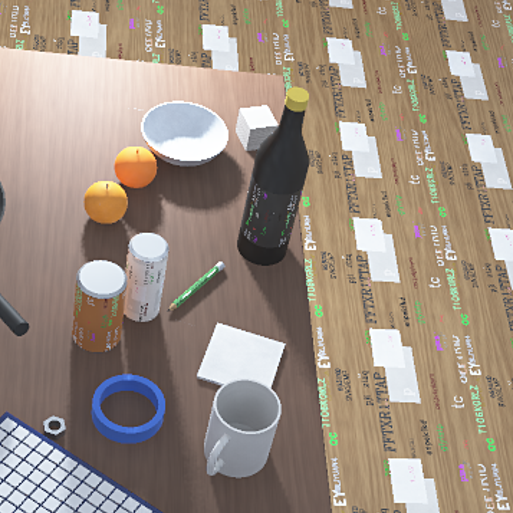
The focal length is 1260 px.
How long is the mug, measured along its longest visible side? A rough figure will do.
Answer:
13cm
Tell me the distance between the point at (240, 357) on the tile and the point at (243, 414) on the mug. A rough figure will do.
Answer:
11cm
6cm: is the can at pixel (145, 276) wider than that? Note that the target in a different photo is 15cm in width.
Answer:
No
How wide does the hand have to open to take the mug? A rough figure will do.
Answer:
8cm
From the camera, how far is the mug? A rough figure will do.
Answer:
166cm
